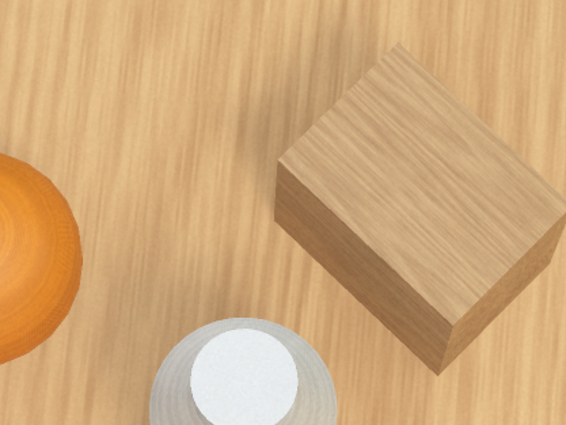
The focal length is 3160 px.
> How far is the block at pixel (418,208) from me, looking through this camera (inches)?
37.6 inches.
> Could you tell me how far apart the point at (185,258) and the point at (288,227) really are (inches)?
1.4 inches.
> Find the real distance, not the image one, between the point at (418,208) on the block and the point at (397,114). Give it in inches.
1.2 inches.
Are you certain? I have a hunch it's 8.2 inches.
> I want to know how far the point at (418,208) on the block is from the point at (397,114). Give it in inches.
1.2 inches.
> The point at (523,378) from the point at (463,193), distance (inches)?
3.3 inches.
